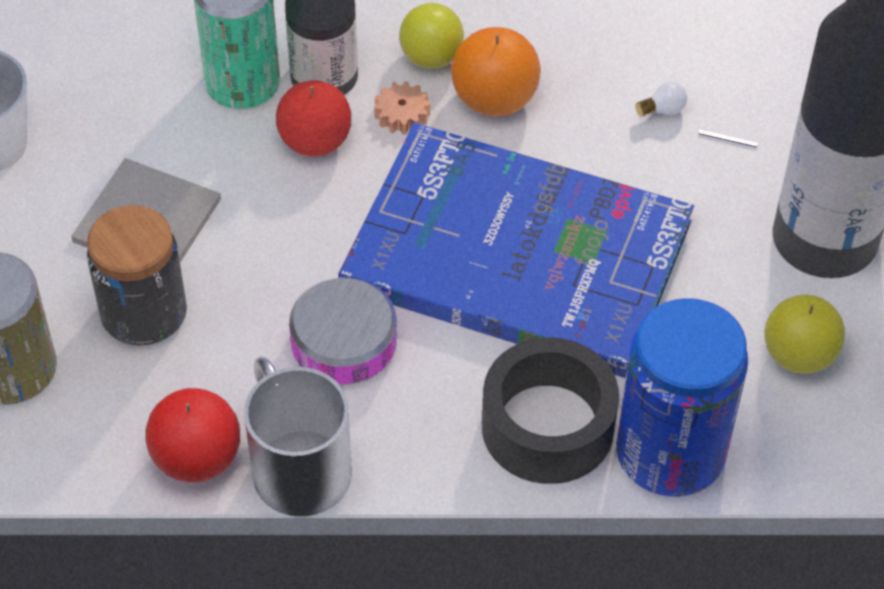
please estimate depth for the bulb 1.78 m.
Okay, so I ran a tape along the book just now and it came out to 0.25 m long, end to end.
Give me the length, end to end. 0.25 m.
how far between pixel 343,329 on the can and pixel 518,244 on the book 0.17 m.
